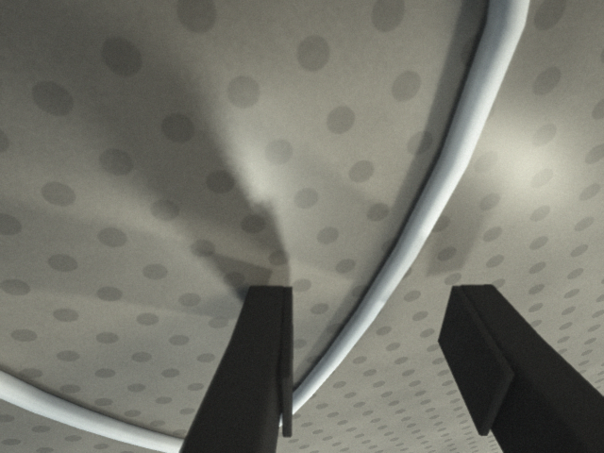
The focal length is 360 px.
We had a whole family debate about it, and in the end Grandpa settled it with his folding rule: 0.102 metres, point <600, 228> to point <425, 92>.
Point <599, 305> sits 0.176 metres from the camera.
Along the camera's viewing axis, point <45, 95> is 0.07 metres out.
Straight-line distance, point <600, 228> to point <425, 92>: 0.102 metres.
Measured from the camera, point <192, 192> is 0.09 metres away.
